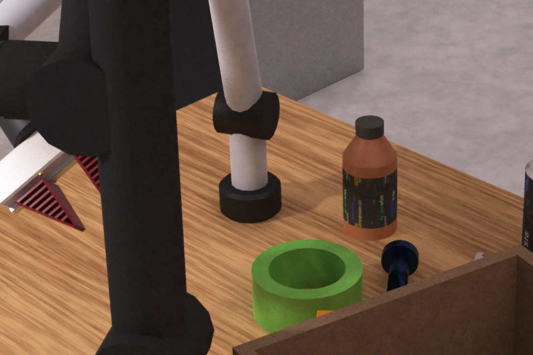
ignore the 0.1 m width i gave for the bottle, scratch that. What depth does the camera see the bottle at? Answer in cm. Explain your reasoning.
Actual size ≈ 5.7 cm
Edge pixels: (342, 178), (397, 178)
Size in the image = 397 - 342 = 55 px
Focal length ≈ 1630 px
Depth = focal length · actual size / size in the image = 1630 · 5.7 / 55 = 168.9 cm
